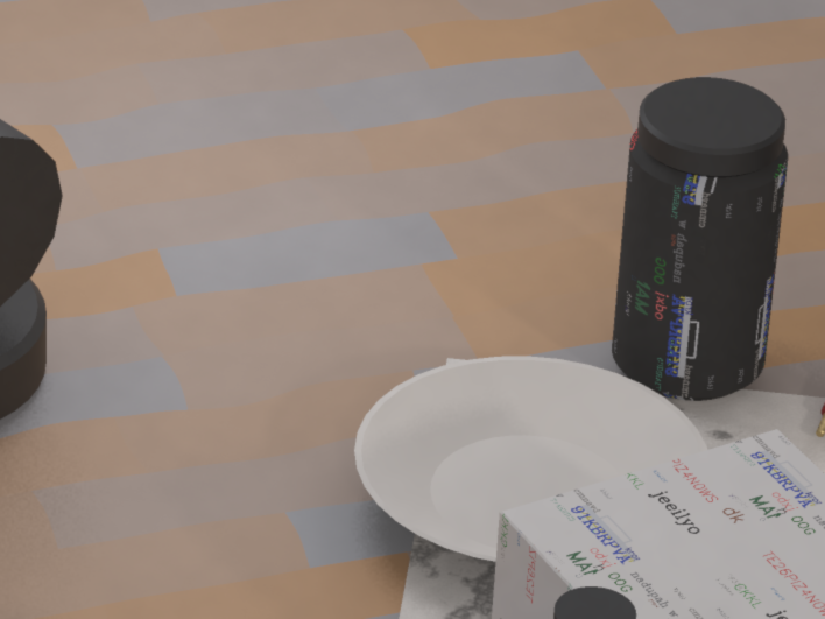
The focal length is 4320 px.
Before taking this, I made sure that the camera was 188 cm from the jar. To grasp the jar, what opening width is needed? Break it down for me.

Distance from the camera = 188.0 cm (as stated)
Edges: (623, 231), (777, 245)
Apparent span = sqrt((777 - 623)^2 + (245 - 231)^2) = 155 px
Actual span = distance from the camera * apparent span / focal length = 188.0 * 155 / 4320 = 6.7 cm
